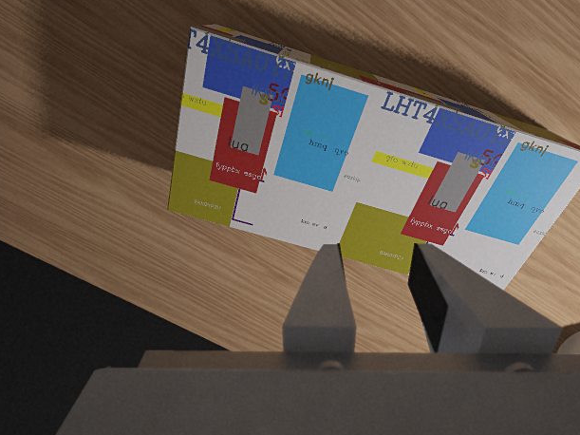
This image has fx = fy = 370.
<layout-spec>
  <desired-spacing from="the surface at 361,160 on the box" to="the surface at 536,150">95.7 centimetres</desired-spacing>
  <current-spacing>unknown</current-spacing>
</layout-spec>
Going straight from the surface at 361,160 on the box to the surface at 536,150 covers 9.2 centimetres.
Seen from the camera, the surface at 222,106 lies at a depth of 19.3 centimetres.
